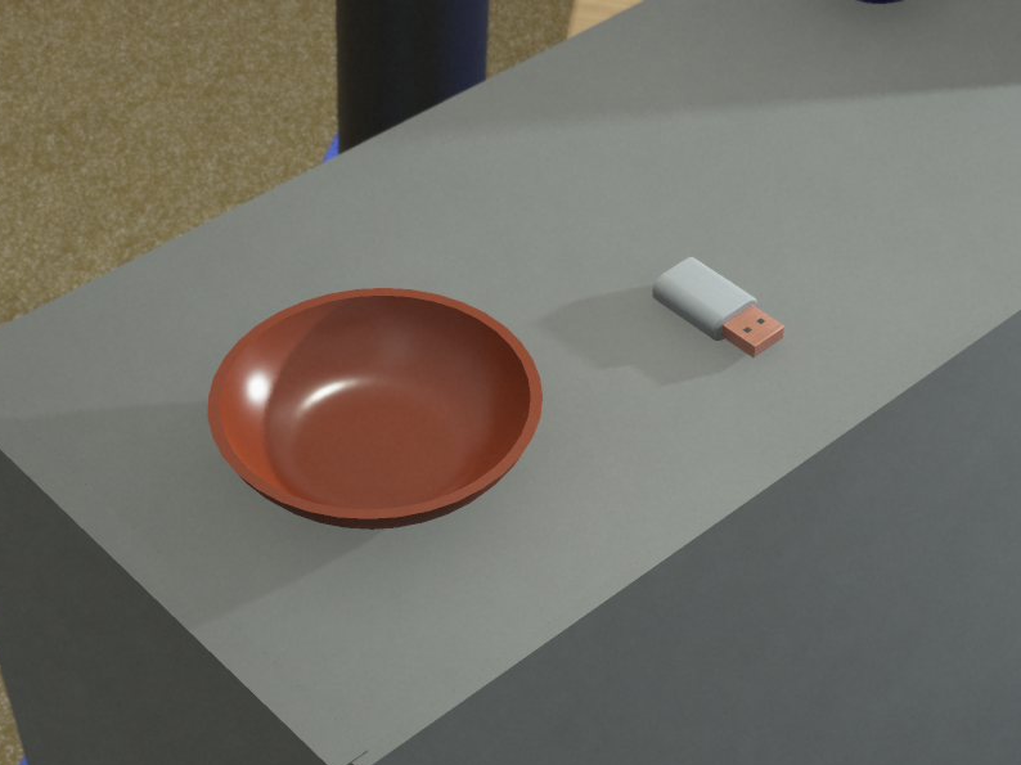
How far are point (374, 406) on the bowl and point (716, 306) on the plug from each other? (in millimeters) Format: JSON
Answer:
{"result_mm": 97}
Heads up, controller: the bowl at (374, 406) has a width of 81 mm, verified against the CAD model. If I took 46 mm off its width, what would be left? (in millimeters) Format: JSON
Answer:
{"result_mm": 35}
